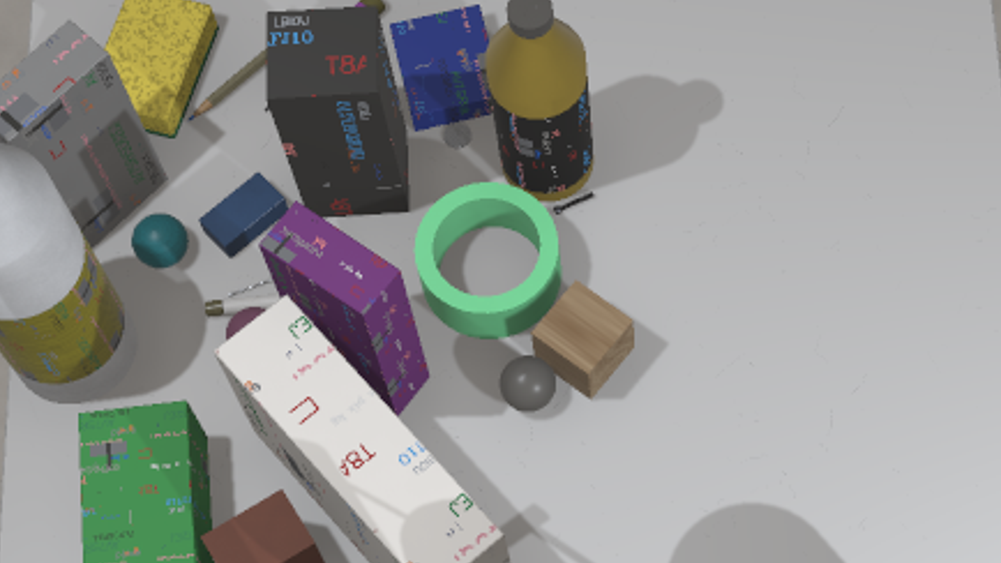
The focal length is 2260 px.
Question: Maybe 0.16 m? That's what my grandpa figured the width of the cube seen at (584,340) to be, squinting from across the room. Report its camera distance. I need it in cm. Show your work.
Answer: True size ≈ 6.1 cm
Edge pixels: (549, 310), (617, 366)
Size in the image = √((617 - 549)² + (366 - 310)²) = 88 px
Depth = focal length × true size / size in the image = 2260 × 6.1 / 88 = 156.7 cm
